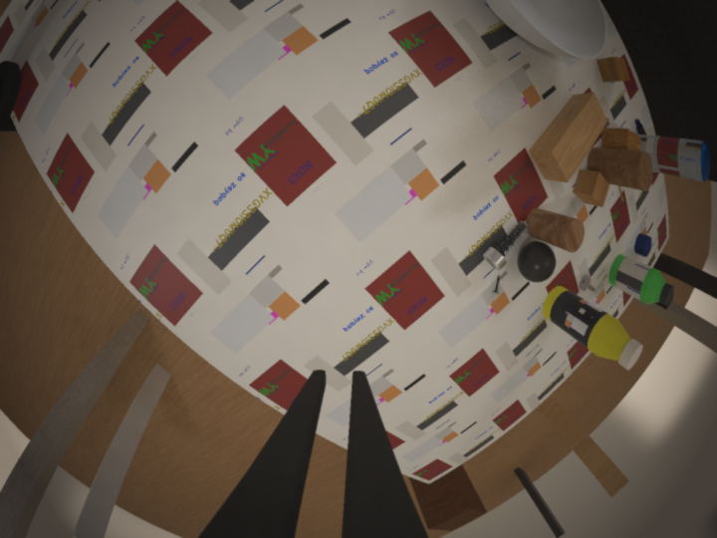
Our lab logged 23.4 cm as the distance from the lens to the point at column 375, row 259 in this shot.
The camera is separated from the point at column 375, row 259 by 23.4 cm.
